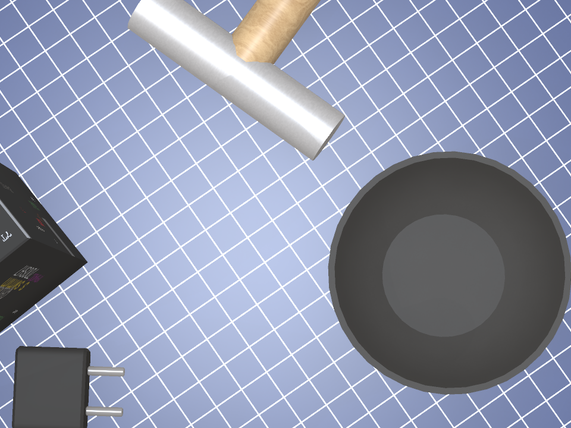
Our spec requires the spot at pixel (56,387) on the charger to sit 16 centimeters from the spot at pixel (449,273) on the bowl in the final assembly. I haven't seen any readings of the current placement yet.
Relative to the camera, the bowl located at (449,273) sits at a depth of 76 centimeters.
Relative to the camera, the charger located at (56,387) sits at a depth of 74.3 centimeters.
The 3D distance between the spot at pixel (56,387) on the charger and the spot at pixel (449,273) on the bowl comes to 19.5 centimeters.
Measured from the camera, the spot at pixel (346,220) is 73.1 centimeters away.
